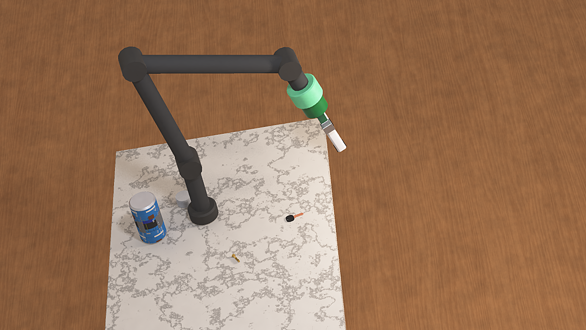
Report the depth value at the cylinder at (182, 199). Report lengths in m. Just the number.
3.5
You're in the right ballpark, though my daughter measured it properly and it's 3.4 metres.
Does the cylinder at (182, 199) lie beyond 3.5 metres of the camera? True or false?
False.
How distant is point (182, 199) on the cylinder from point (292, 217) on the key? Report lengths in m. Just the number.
0.3
